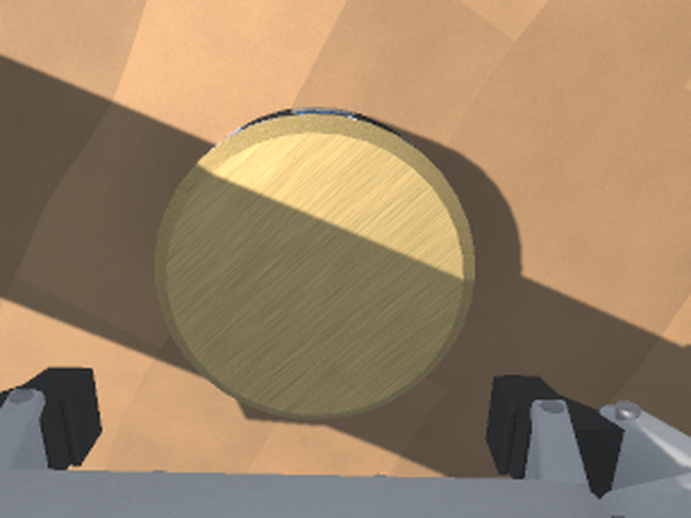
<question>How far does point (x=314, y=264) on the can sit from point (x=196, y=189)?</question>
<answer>Roughly 35 mm</answer>
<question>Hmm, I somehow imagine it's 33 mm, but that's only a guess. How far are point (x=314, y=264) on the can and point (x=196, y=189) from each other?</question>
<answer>Roughly 35 mm</answer>
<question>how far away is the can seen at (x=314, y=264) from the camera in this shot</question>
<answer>Roughly 162 mm</answer>
